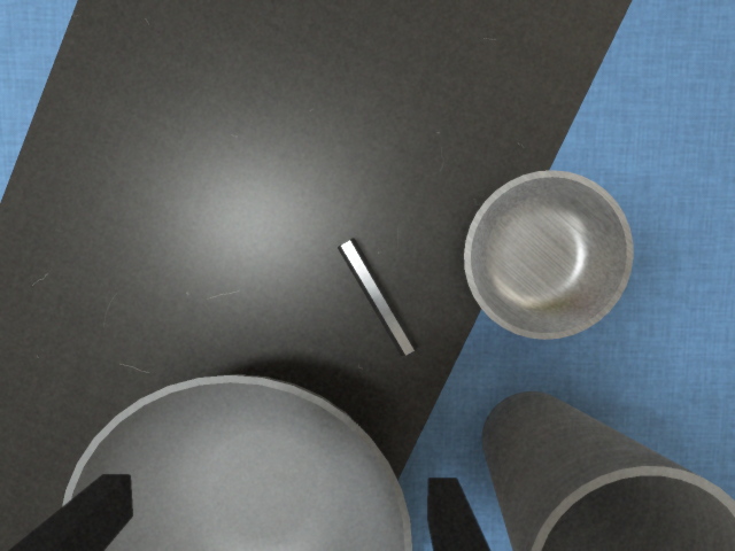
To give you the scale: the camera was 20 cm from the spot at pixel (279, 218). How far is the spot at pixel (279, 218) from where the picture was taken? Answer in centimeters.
20 cm
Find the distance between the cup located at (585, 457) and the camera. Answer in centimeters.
approximately 13.2 cm
